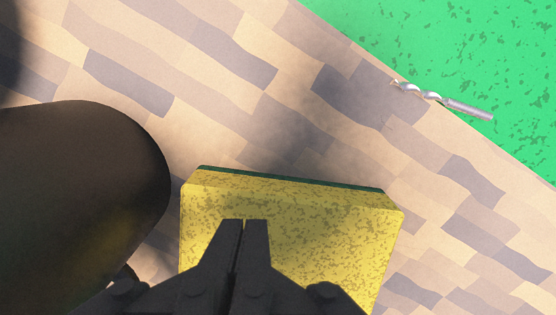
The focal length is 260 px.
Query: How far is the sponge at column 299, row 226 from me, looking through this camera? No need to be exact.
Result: roughly 5 in
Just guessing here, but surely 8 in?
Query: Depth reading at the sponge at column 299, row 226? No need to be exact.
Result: roughly 5 in
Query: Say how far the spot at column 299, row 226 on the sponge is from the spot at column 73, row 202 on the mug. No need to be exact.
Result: roughly 4 in
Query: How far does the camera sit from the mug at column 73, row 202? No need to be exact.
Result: roughly 3 in
